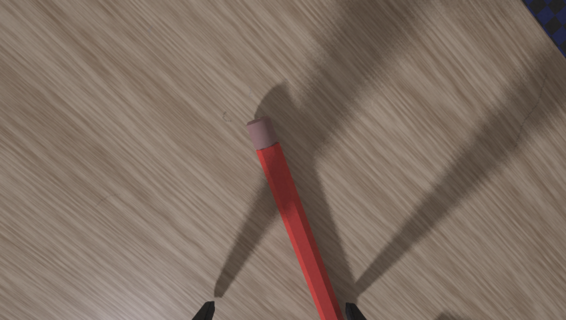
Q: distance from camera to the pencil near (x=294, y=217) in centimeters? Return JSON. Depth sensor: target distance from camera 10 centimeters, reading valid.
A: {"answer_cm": 10}
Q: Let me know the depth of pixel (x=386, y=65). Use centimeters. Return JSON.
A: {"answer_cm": 9.8}
